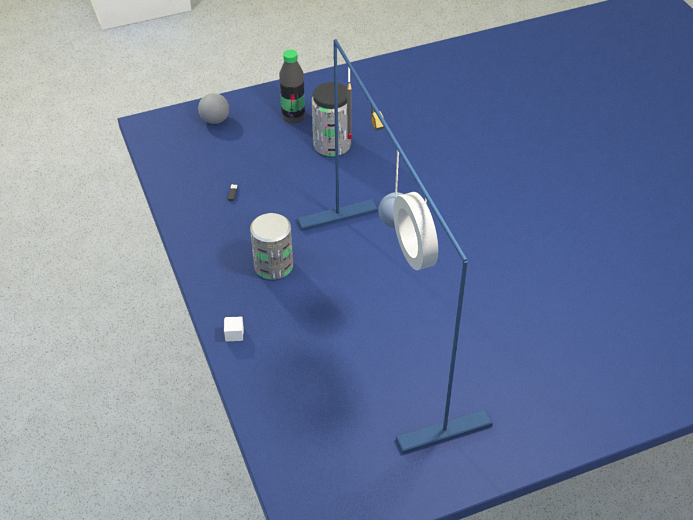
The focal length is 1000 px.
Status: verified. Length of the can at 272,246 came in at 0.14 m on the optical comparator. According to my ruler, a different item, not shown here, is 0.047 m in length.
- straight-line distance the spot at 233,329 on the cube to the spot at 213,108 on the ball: 0.67 m
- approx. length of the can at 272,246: 0.14 m
